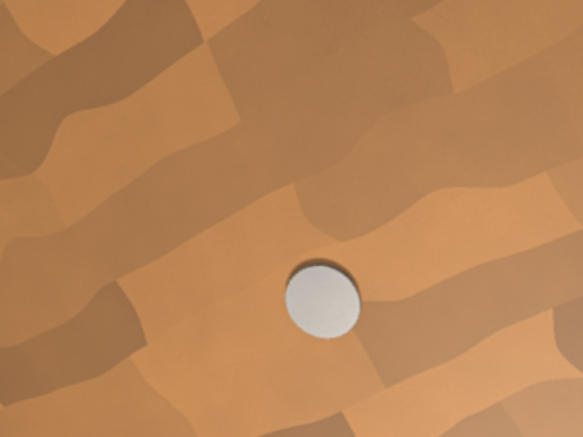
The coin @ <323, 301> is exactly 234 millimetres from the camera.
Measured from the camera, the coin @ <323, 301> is 234 millimetres away.
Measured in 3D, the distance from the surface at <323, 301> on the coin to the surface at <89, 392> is 94 millimetres.
